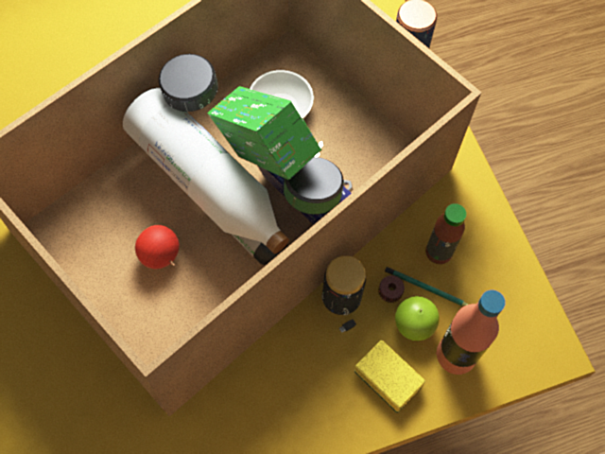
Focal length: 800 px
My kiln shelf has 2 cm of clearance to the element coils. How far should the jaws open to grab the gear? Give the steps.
Distance ≈ 121.8 cm
Edges: (380, 284), (403, 293)
Apparent size = √((403 - 380)² + (293 - 284)²) = 25 px
True size = distance × apparent size / focal length = 121.8 × 25 / 800 = 3.8 cm
